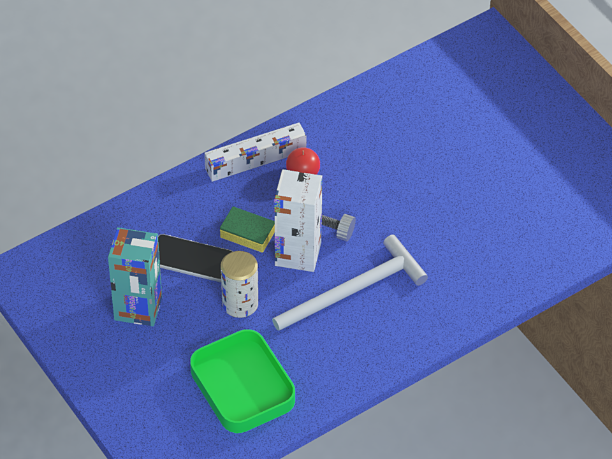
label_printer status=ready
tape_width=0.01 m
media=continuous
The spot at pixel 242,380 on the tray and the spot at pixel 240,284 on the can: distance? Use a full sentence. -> The Euclidean distance from the spot at pixel 242,380 on the tray to the spot at pixel 240,284 on the can measures 0.17 m.
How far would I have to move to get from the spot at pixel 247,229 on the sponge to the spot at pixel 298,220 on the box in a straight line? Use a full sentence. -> The direct distance between the spot at pixel 247,229 on the sponge and the spot at pixel 298,220 on the box works out to 0.17 m.
